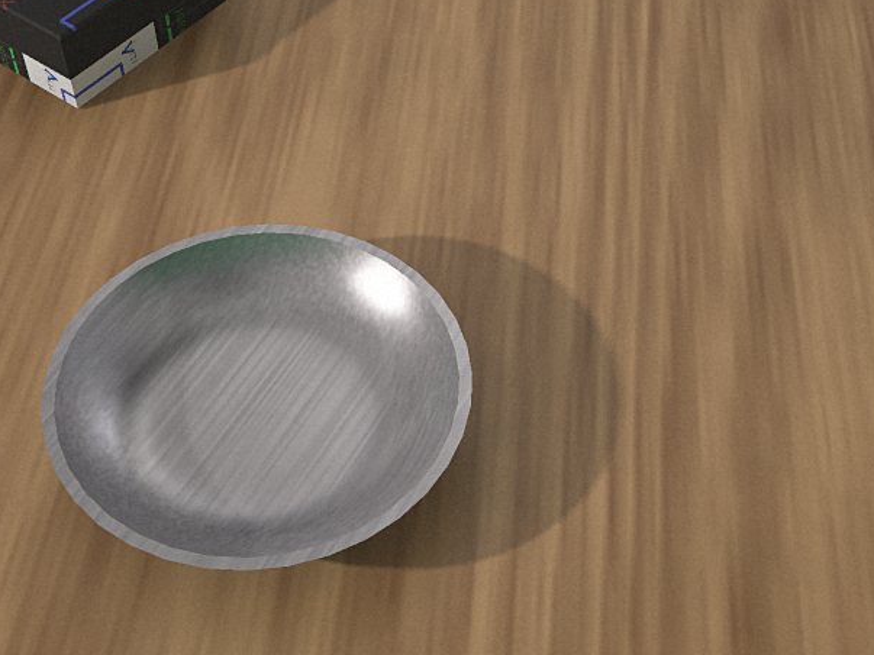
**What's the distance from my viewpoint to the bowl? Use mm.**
325 mm

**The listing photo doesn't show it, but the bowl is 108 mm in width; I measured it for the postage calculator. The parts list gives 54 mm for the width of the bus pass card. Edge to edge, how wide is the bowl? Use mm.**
108 mm

